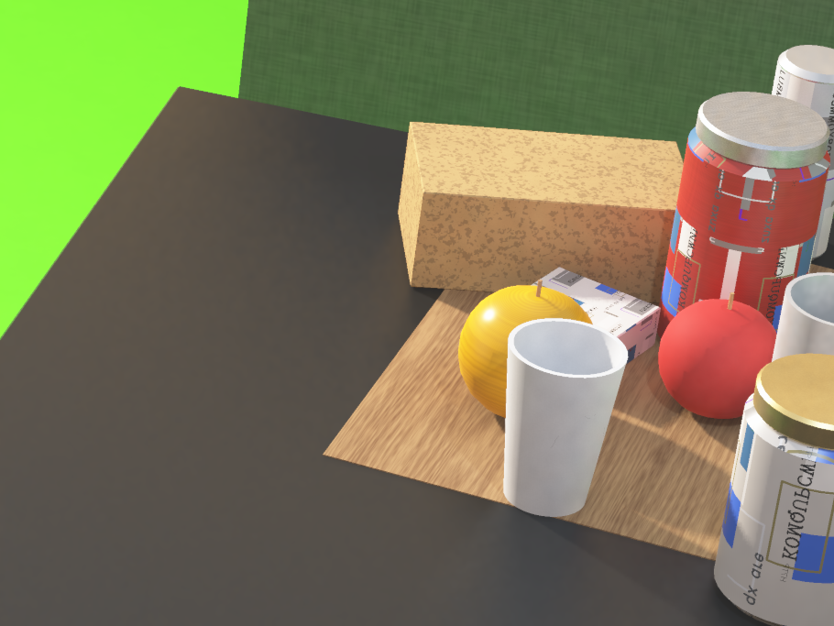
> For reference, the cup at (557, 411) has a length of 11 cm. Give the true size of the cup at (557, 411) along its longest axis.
11 cm
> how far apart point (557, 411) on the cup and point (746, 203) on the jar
about 23 cm
